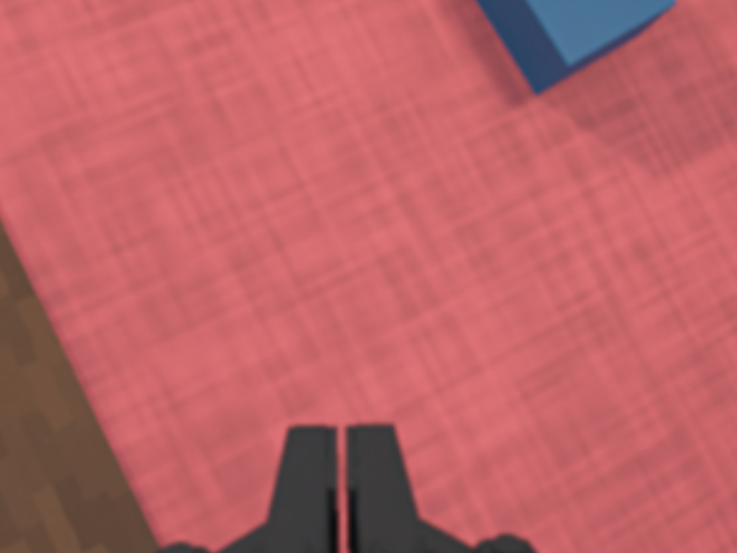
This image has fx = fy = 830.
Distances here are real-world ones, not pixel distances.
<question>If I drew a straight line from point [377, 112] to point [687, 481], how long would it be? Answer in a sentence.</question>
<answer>It's about 15 cm.</answer>
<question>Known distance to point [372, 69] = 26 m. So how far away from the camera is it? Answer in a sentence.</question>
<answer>About 26 cm, going by the photo. Is 26 m a typo?</answer>
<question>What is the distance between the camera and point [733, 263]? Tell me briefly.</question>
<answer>27.5 cm.</answer>
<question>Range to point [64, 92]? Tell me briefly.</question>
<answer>Maybe 23.8 cm.</answer>
